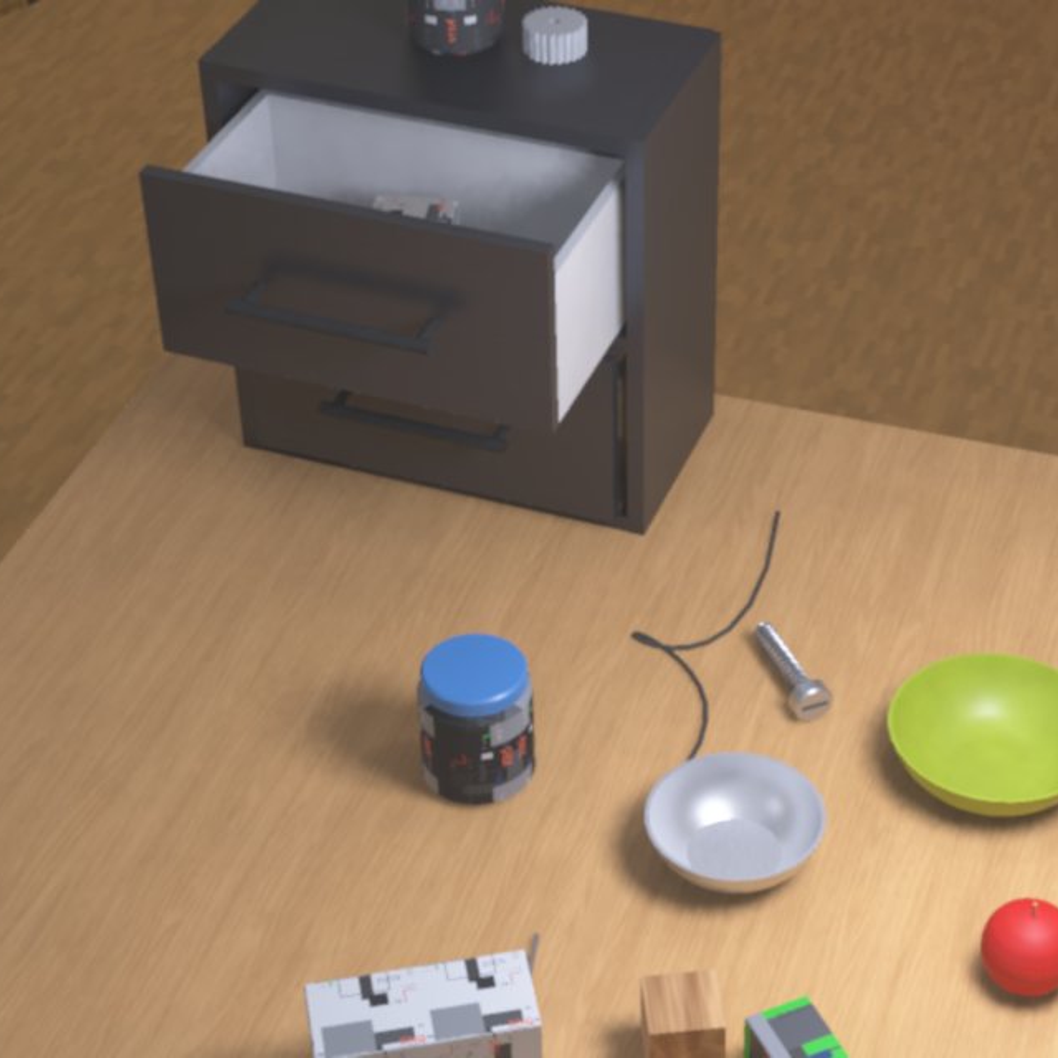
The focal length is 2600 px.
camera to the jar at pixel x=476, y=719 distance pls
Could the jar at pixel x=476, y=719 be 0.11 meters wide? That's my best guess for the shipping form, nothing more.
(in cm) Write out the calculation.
True size: about 7.7 cm
Edges: (419, 723), (532, 715)
Apparent size = sqrt((532 - 419)^2 + (723 - 715)^2) = 113 px
Depth = focal length * true size / apparent size = 2600 * 7.7 / 113 = 177.2 cm
